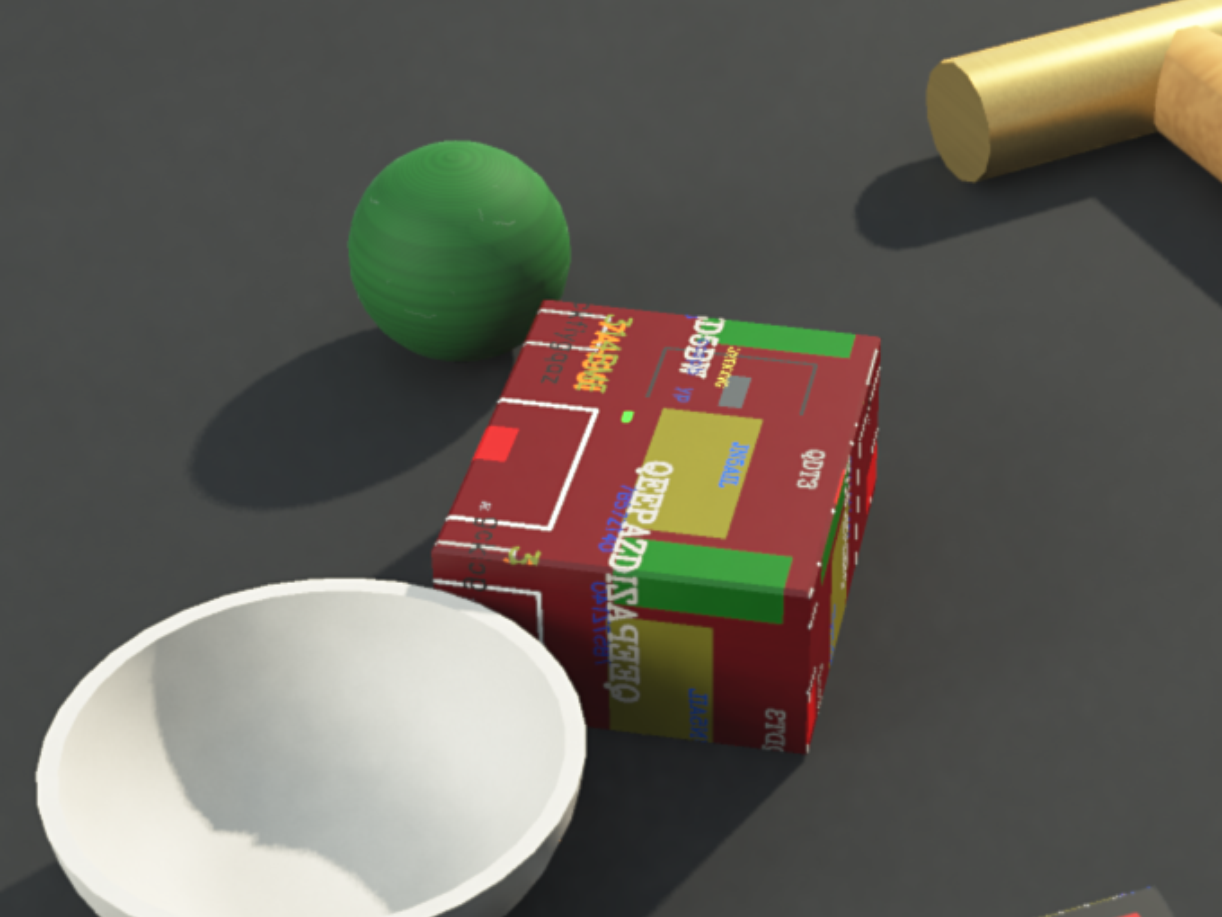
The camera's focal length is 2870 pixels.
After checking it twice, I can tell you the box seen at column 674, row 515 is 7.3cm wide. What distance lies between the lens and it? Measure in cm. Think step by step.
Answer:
Physical size ≈ 7.3 cm (as stated)
Endpoints: (456, 497), (859, 548)
Apparent size = √((859 − 456)² + (548 − 497)²) = 406 px
Distance = focal length × physical size ÷ apparent size = 2870 × 7.3 ÷ 406 = 51.6 cm
